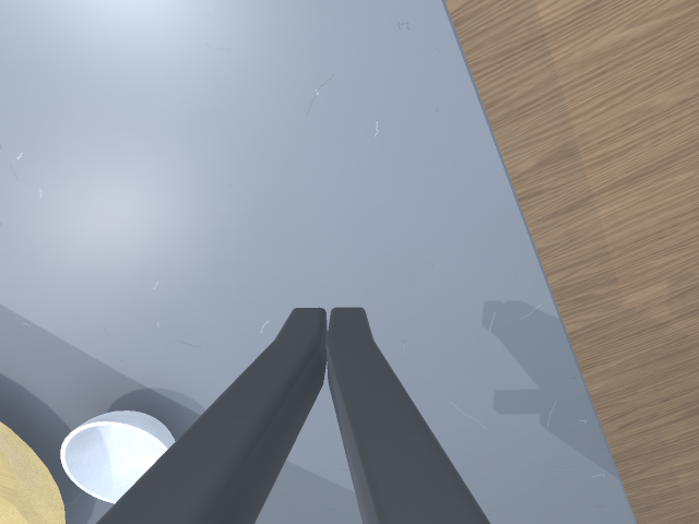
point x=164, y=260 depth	25.3 cm
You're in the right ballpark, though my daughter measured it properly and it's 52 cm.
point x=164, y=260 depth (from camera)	52 cm
